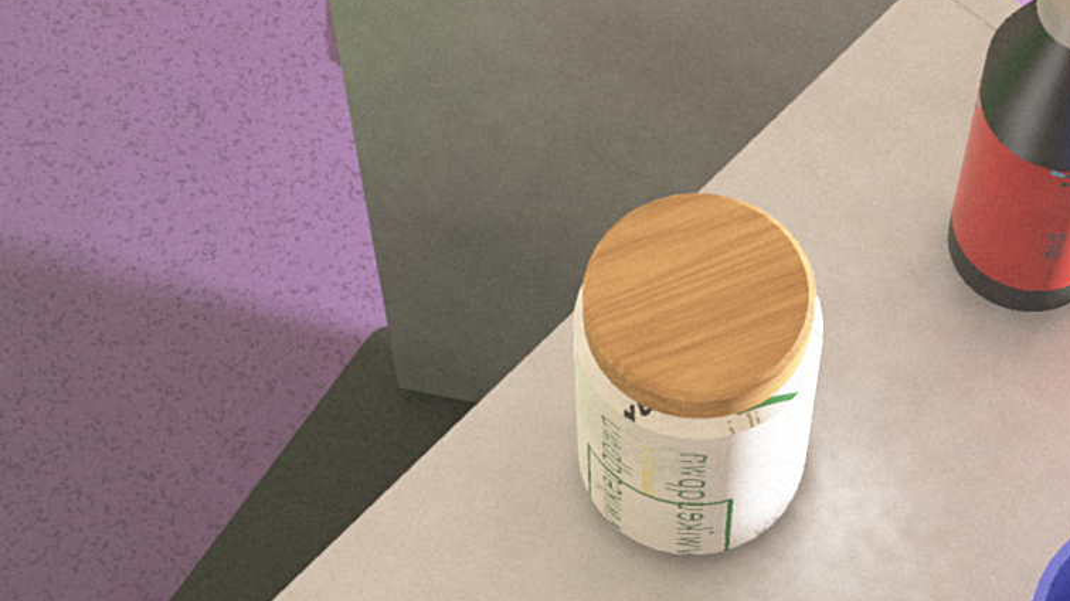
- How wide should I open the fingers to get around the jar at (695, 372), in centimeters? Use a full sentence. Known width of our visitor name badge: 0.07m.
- The true width of the jar at (695, 372) is 6.6 cm.
